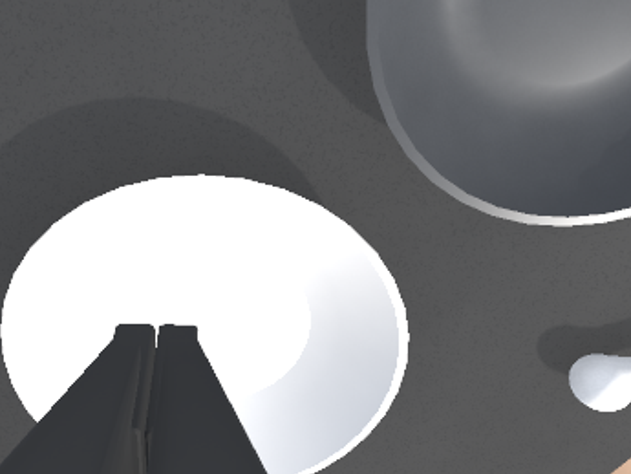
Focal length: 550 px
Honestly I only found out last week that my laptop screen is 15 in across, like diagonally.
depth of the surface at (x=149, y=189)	6 in.
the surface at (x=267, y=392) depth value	9 in.
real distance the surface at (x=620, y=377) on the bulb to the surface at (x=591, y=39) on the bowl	5 in.
